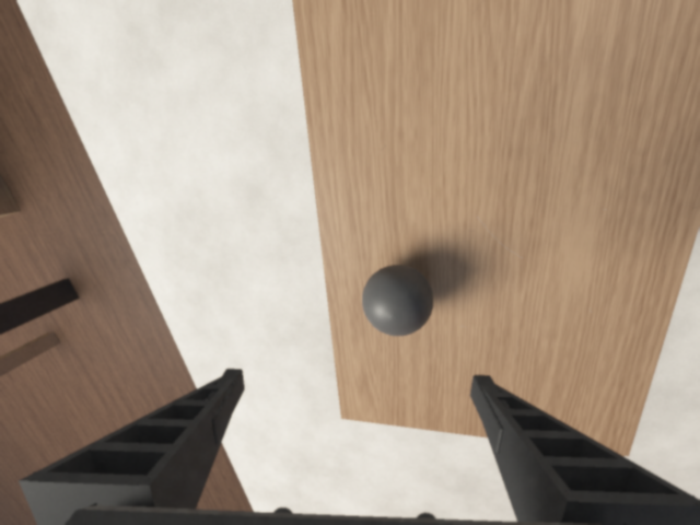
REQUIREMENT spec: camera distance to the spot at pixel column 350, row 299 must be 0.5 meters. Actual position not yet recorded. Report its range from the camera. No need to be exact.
0.3 meters
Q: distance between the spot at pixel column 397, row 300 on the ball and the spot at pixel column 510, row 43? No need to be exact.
0.18 meters
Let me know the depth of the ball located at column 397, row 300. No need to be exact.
0.23 meters
